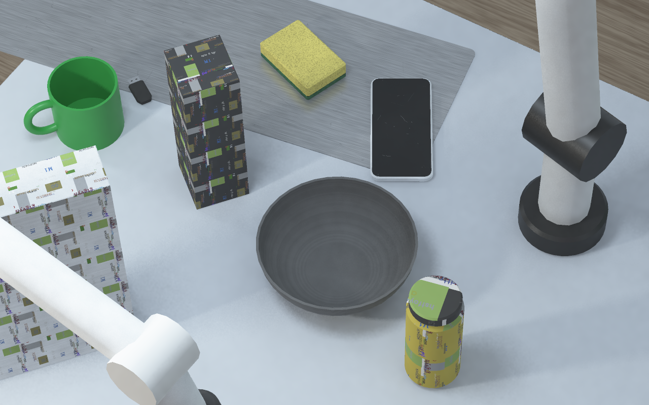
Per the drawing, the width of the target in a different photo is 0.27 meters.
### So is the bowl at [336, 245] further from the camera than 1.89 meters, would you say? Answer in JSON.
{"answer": true}

